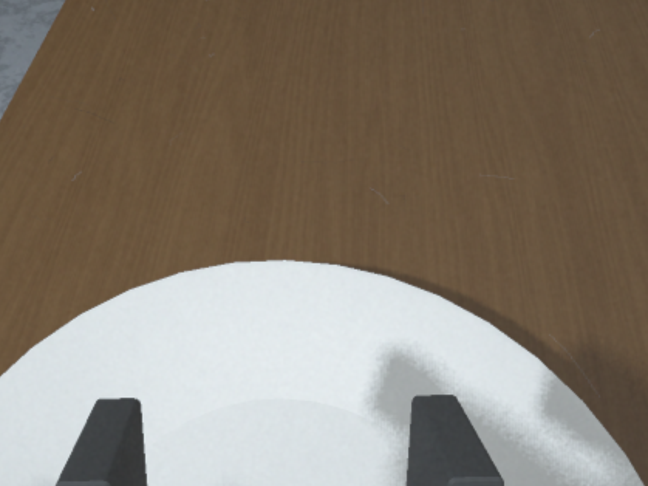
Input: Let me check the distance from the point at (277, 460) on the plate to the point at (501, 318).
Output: 0.12 m
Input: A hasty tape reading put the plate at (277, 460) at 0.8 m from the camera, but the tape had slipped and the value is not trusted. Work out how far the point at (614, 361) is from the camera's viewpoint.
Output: 0.28 m
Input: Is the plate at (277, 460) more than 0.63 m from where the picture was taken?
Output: no
